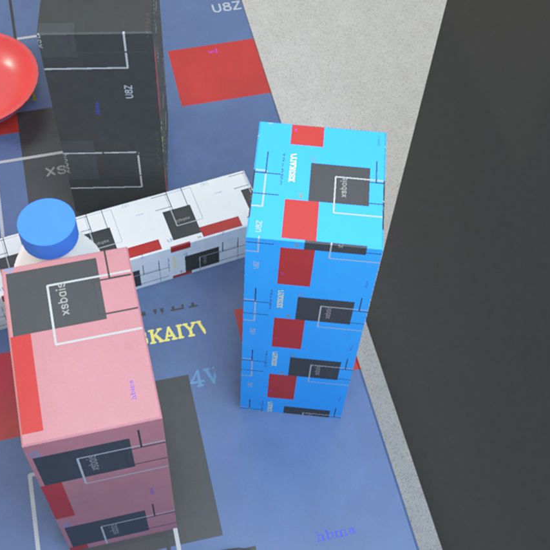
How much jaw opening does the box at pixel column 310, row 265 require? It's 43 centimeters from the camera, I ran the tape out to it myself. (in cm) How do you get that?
Distance from the camera = 43.0 cm, as given
Endpoints: (244, 265), (375, 276)
Apparent size = √((375 - 244)² + (276 - 265)²) = 131 px
Focal length ≈ 960 px
True size = distance from the camera × apparent size / focal length = 43.0 × 131 / 960 = 5.9 cm
